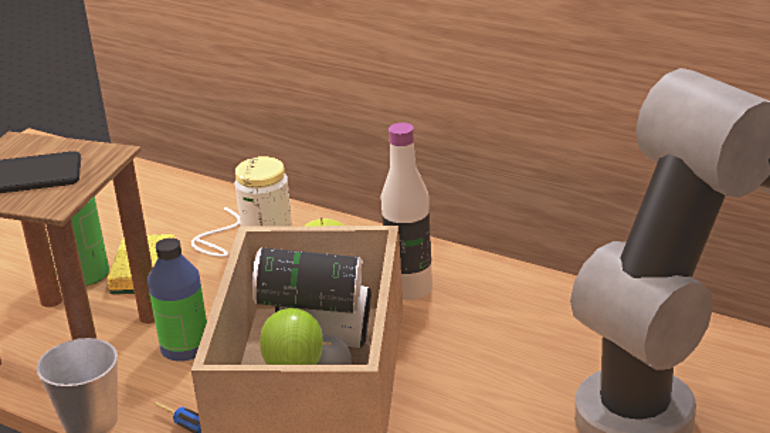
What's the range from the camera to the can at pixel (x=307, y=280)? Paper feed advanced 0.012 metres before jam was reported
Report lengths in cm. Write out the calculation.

True span ≈ 6.2 cm
Edge pixels: (304, 307), (309, 253)
Span in pixels = sqrt((309 - 304)^2 + (307 - 253)^2) = 54 px
Focal length ≈ 1330 px
Depth = focal length * true span / span in pixels = 1330 * 6.2 / 54 = 152.7 cm
